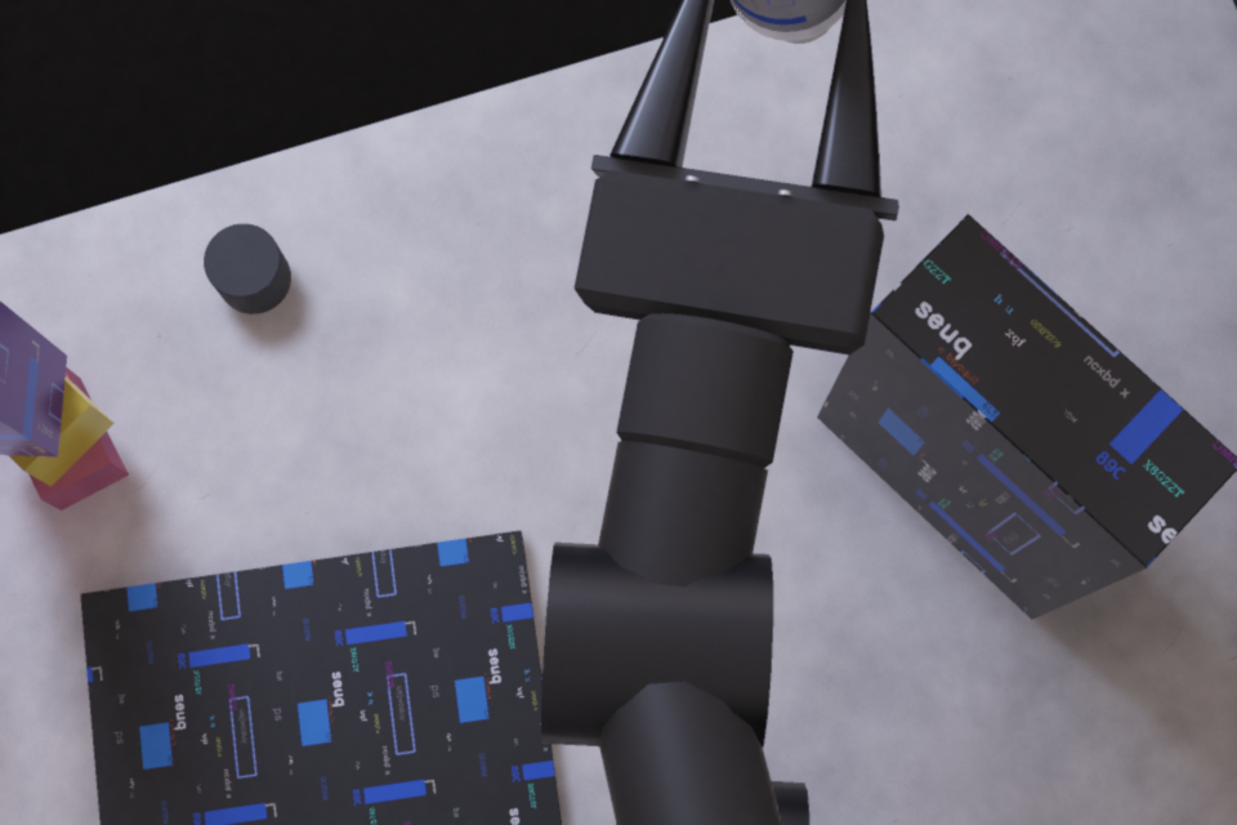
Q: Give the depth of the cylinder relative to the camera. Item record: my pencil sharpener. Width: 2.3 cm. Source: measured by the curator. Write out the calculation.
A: Physical size ≈ 3.8 cm
Edges: (216, 289), (278, 248)
Size in pixels = sqrt((278 - 216)^2 + (289 - 248)^2) = 74 px
Focal length ≈ 1860 px
Distance from the camera = focal length * physical size / size in pixels = 1860 * 3.8 / 74 = 95.5 cm
